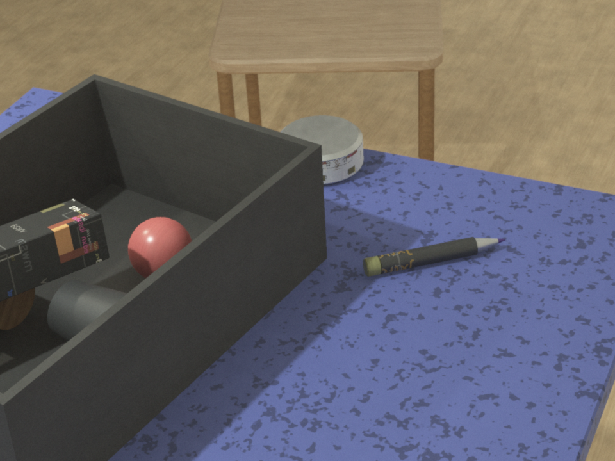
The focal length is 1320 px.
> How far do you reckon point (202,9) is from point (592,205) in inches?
roughly 101.6 inches
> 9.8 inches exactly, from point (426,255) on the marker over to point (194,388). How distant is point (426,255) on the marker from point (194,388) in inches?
9.8 inches
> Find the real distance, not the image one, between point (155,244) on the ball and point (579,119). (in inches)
roughly 83.9 inches
